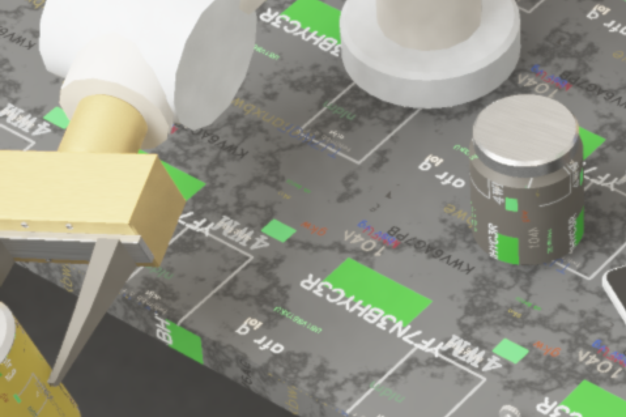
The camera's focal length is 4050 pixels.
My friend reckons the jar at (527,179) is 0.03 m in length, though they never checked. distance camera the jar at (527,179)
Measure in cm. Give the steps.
Actual size ≈ 11.8 cm
Edges: (526, 94), (526, 264)
Size in the image = 264 − 94 = 170 px
Distance from the camera = focal length × actual size / size in the image = 4050 × 11.8 / 170 = 281.1 cm
